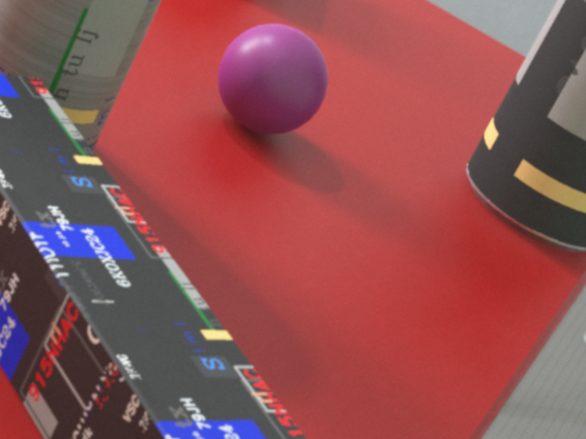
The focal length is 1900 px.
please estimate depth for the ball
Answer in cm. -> about 71.5 centimetres
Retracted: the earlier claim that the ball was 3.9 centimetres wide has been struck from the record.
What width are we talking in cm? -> about 4.1 centimetres
